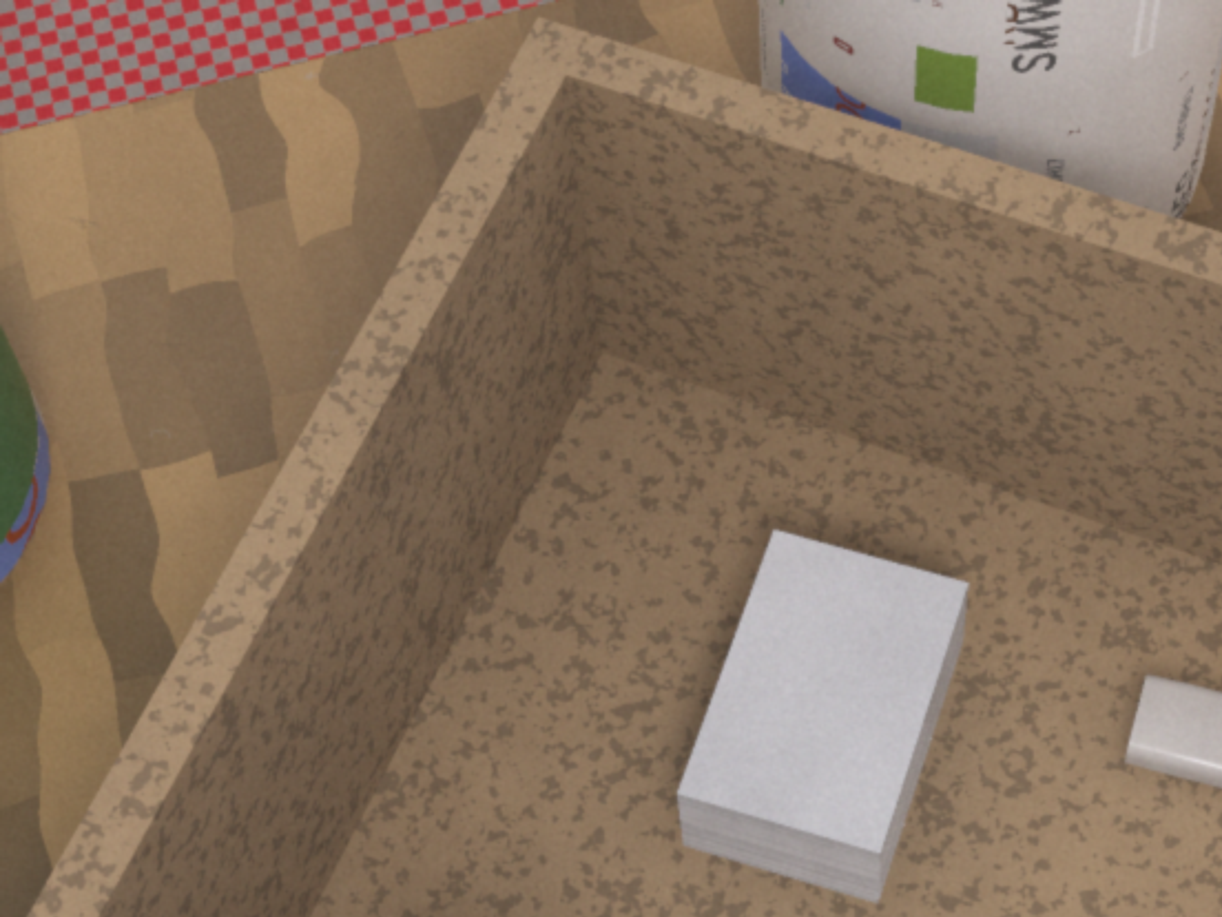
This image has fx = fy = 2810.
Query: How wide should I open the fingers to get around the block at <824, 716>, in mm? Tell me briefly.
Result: About 32 millimeters across.
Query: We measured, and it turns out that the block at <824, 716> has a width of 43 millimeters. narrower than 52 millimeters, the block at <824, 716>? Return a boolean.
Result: True
